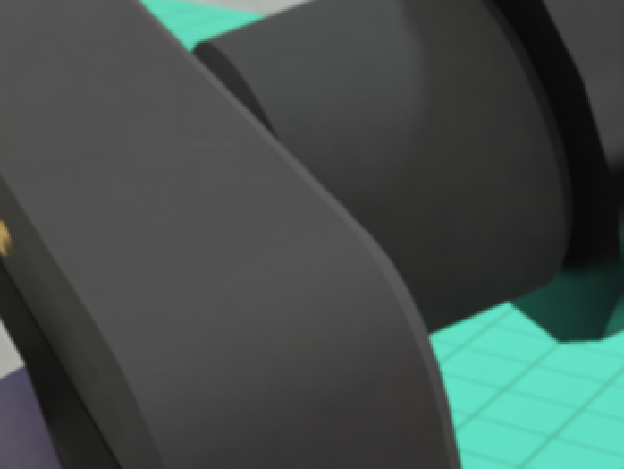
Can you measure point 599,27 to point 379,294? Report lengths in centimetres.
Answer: roughly 6.7 centimetres
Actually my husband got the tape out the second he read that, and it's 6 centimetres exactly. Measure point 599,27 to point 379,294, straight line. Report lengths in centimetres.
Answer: According to the information above, 6 centimetres.
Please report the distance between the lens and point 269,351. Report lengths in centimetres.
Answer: Depth: 19.1 centimetres.
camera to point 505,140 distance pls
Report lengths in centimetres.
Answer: It's 24.1 centimetres away.
